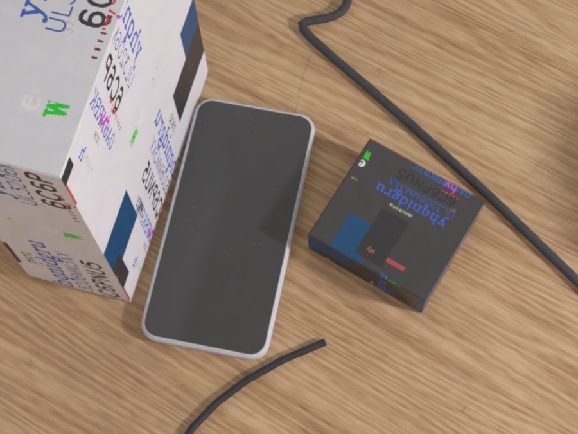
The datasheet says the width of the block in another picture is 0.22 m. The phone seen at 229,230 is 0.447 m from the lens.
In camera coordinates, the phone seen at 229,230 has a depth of 0.447 m.
